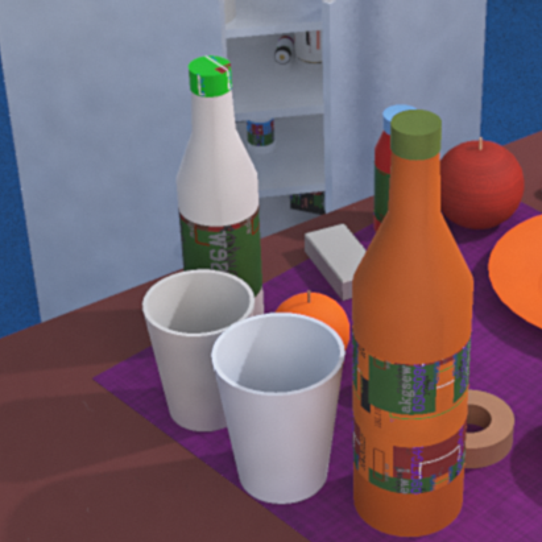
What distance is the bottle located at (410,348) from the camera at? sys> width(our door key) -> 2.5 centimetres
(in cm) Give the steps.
True span ≈ 7.4 cm
Edges: (352, 323), (471, 323)
Apparent span = 471 − 352 = 119 px
Focal length ≈ 1630 px
Depth = focal length × true span ÷ apparent span = 1630 × 7.4 ÷ 119 = 101.4 cm
